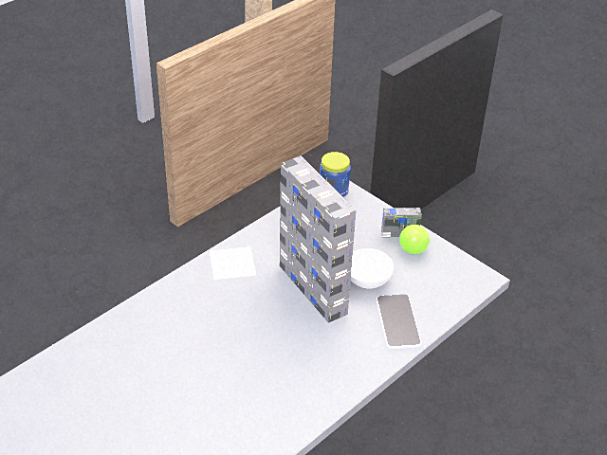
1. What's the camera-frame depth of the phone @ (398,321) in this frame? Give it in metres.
It's roughly 2.1 meters from the lens.
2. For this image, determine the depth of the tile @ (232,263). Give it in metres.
2.3 meters or so.
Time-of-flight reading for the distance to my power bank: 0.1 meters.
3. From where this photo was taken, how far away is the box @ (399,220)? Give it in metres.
Its depth is about 2.3 meters.
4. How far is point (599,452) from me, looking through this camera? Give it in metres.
That's 2.9 meters.
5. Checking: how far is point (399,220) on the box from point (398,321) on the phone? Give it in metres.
Approximately 0.3 meters.
